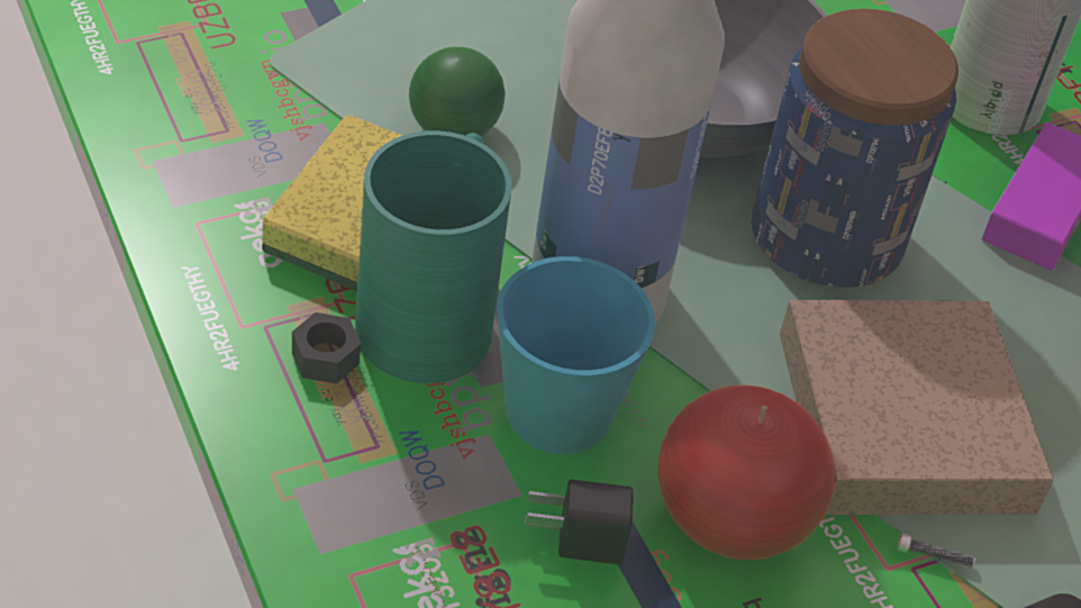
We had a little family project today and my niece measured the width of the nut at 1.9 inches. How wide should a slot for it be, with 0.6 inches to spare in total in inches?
2.5 inches
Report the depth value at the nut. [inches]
52.8 inches
